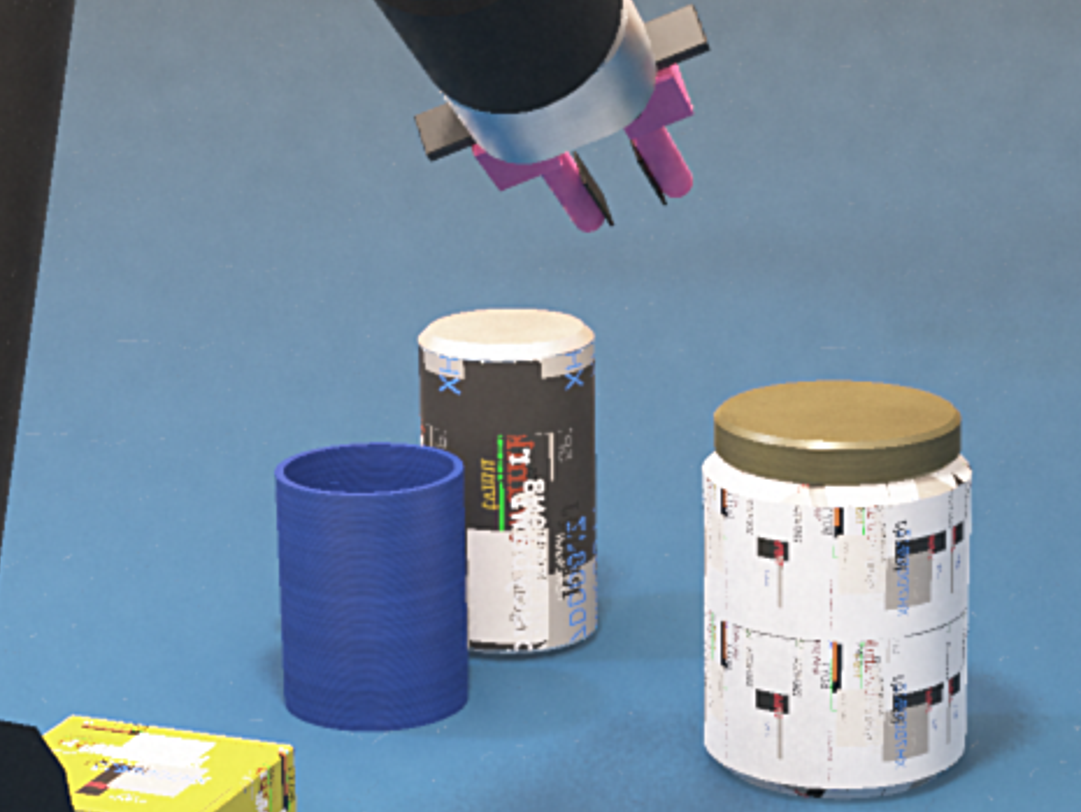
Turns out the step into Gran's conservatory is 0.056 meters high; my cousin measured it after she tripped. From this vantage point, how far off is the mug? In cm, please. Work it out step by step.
True size ~ 11.0 cm
Edges: (368, 442), (375, 731)
Size in the image = sqrt((375 - 368)**2 + (731 - 442)**2) = 289 px
Focal length ~ 3090 px
Depth = focal length * true size / size in the image = 3090 * 11.0 / 289 = 117.6 cm
